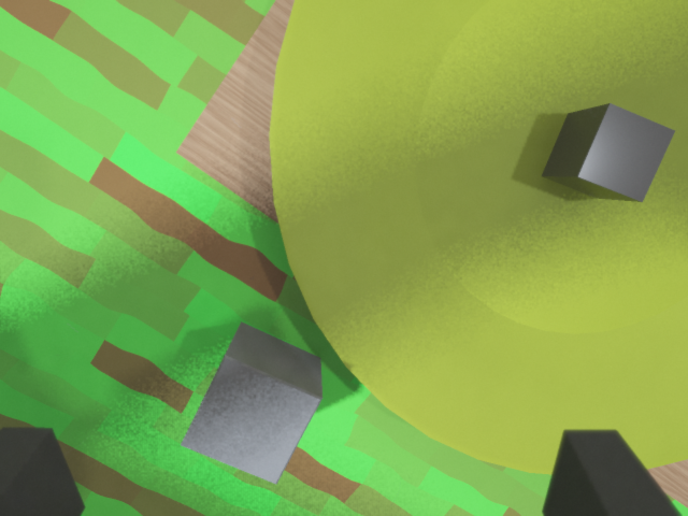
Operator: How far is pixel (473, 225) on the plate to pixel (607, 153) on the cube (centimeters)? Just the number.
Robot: 5.4
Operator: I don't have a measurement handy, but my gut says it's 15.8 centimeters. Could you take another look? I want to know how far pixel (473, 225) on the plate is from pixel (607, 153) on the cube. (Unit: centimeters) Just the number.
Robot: 5.4
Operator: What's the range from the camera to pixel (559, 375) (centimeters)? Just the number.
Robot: 20
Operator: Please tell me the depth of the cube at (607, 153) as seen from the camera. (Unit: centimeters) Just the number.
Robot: 16.2
